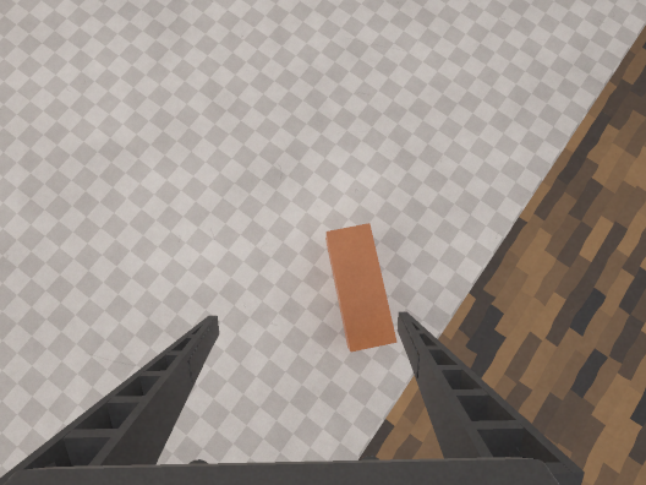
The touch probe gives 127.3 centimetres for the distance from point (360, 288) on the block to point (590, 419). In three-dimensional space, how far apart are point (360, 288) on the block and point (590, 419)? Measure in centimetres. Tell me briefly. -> It's 127.3 centimetres, as stated.
